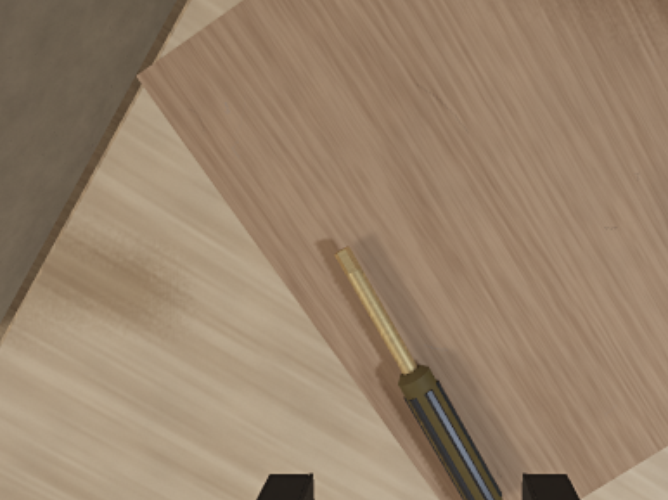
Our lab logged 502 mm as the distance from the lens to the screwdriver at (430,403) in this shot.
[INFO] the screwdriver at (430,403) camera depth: 502 mm
